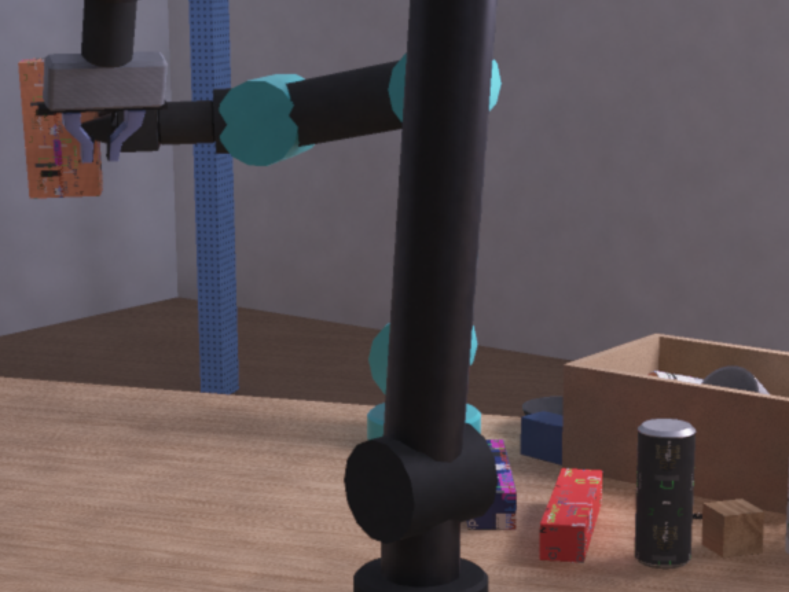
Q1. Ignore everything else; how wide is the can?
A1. 0.05 m

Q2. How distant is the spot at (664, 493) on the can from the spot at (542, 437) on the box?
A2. 0.38 m

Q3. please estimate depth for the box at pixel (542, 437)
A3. 2.04 m

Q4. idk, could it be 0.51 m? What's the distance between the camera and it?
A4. 2.04 m

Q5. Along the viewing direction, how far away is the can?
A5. 1.67 m

